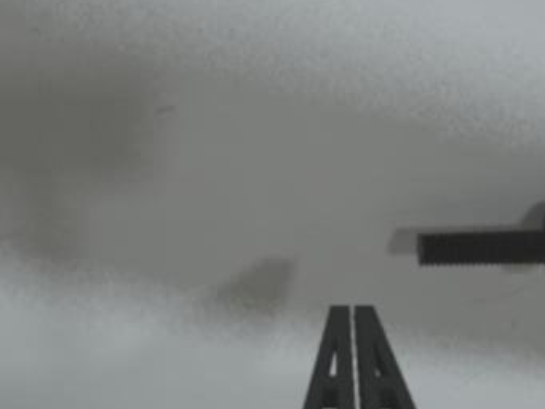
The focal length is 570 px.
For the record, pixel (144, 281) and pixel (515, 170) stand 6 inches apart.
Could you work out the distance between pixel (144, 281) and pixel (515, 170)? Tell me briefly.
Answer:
6 inches, going by the figure you gave.
